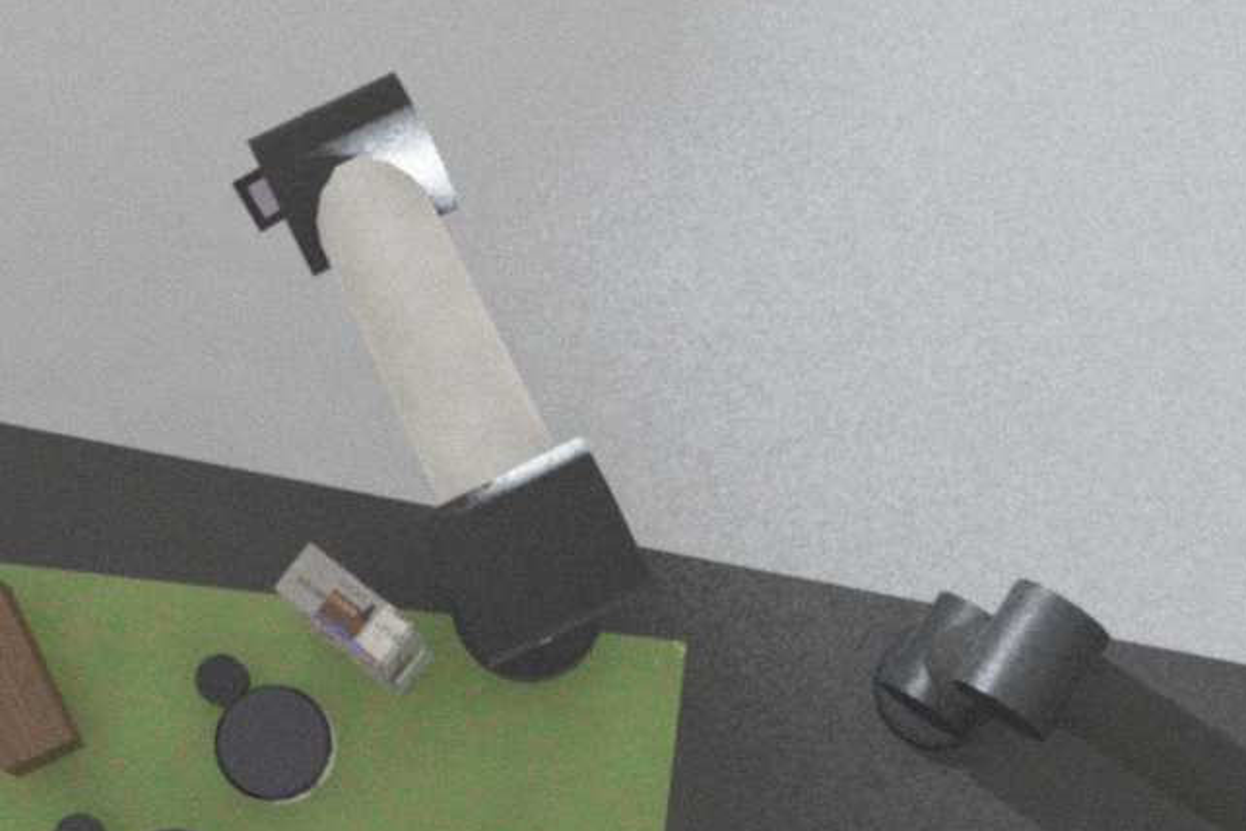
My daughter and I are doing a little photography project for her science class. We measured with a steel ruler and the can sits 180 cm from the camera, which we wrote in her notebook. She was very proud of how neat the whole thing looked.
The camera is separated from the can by 180 cm.
